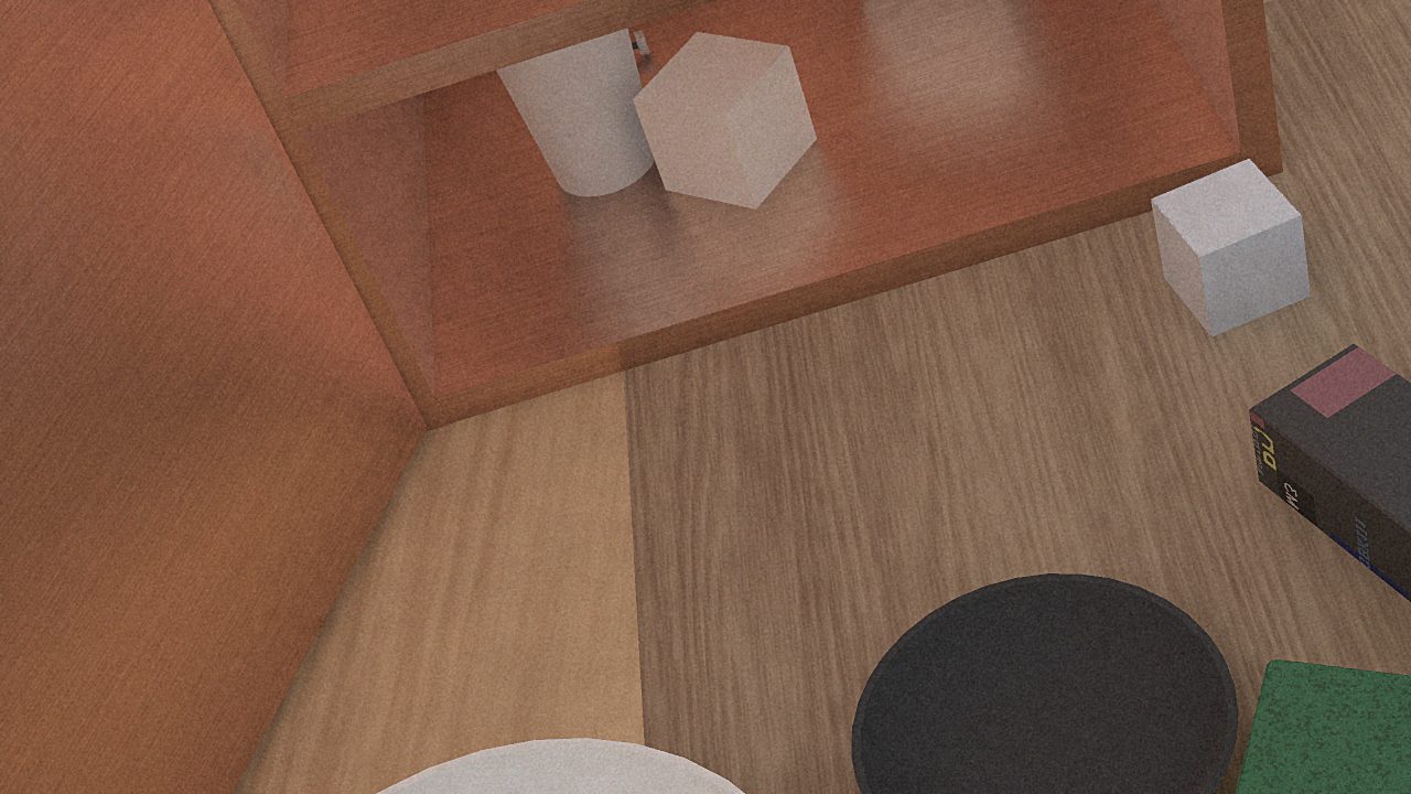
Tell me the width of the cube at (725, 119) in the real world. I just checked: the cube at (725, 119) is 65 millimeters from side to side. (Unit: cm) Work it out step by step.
Physical span ~ 6.5 cm, as given
There's nothing to calculate: the width is 6.5 cm.
